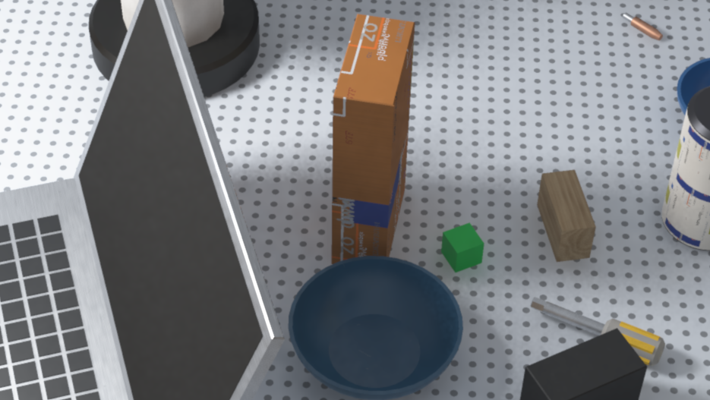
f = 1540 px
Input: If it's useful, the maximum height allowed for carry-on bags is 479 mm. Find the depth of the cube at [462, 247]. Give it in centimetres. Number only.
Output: 115.5
